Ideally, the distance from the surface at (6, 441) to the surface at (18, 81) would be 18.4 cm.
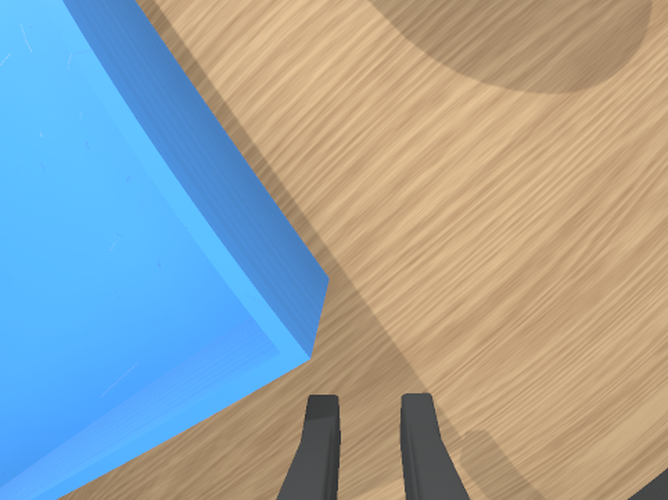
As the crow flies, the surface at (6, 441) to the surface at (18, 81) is 15.6 cm.
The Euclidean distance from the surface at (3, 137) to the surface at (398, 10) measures 13 cm.
